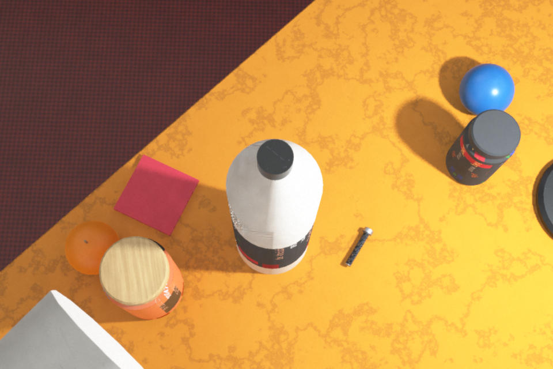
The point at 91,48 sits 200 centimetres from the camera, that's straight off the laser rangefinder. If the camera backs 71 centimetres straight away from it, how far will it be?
It works out to 271 centimetres.
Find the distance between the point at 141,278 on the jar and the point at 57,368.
It comes to 41.2 centimetres.
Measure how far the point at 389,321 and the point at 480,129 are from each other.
I get 25.1 centimetres.
